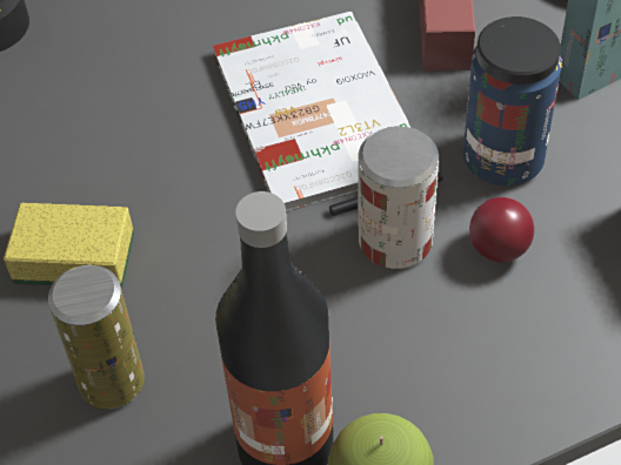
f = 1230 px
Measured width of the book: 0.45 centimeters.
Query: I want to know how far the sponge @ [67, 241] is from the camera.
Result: ~105 centimeters
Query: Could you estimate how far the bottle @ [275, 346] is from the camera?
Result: ~80 centimeters
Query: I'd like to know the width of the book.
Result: Roughly 15 centimeters. The 0.45 centimeters figure must have the wrong number or unit.
